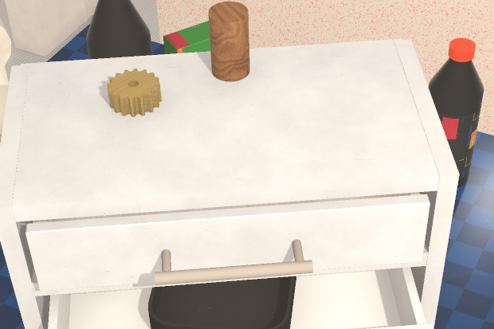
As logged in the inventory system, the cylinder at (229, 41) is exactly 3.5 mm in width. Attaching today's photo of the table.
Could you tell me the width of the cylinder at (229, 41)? 3.5 mm can't be right. It looks like about 3.5 centimeters.
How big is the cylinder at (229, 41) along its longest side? 7.2 centimeters.
